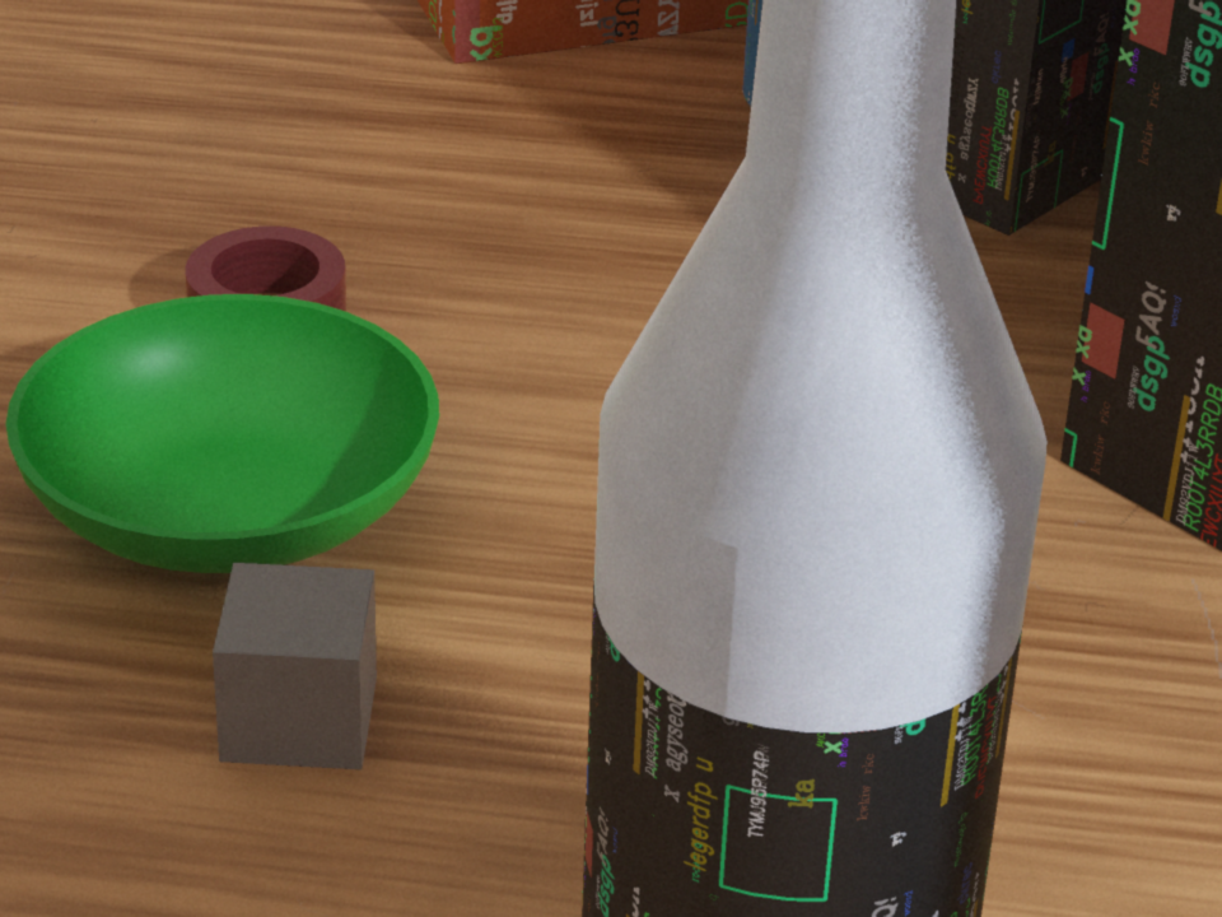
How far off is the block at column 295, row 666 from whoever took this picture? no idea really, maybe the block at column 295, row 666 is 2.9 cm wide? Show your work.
Physical span ≈ 4.1 cm
Edge pixels: (212, 661), (376, 670)
Span in pixels = √((376 - 212)² + (670 - 661)²) = 164 px
Focal length ≈ 2960 px
Depth = focal length × physical span / span in pixels = 2960 × 4.1 / 164 = 74.0 cm
